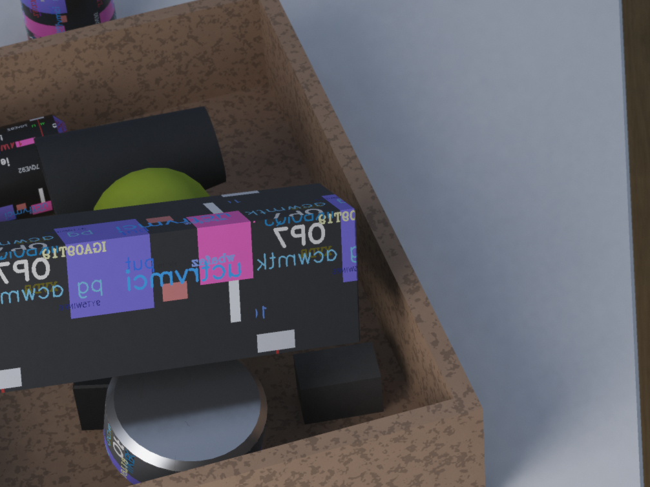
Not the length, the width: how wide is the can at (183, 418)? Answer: 8.6 centimeters
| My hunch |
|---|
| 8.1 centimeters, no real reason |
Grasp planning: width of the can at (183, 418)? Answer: 8.6 centimeters
